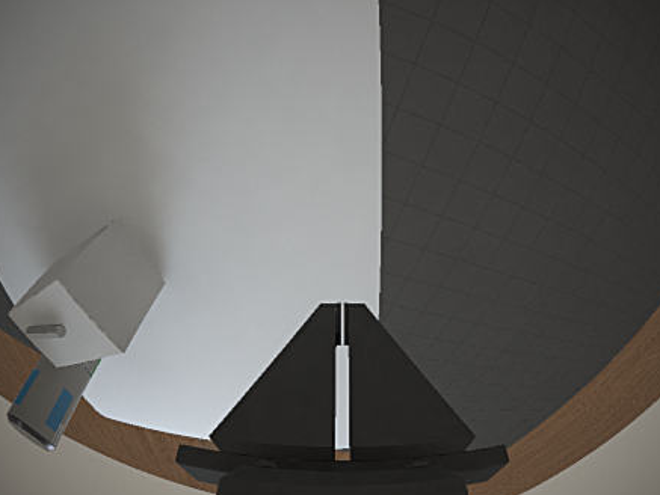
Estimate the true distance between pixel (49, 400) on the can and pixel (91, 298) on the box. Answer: 5 inches
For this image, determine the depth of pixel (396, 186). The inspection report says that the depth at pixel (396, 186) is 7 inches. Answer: 7 inches
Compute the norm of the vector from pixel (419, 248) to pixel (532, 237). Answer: 3 inches
